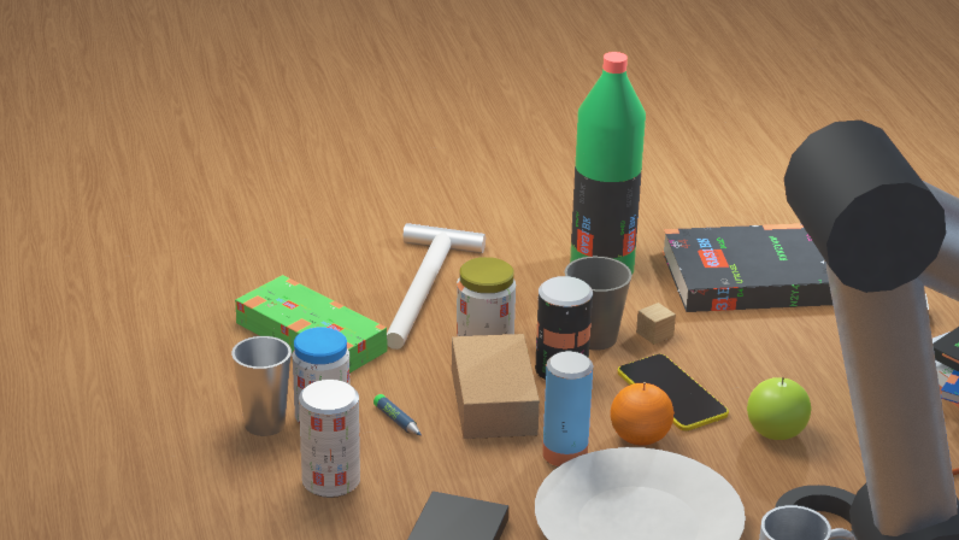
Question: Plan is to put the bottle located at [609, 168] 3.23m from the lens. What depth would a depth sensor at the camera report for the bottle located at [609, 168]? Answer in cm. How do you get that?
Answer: Actual span ≈ 27.7 cm
Endpoints: (601, 256), (616, 51)
Apparent span = √((616 - 601)² + (256 - 51)²) = 206 px
Focal length ≈ 1980 px
Distance from the camera = focal length × actual span / apparent span = 1980 × 27.7 / 206 = 266.2 cm
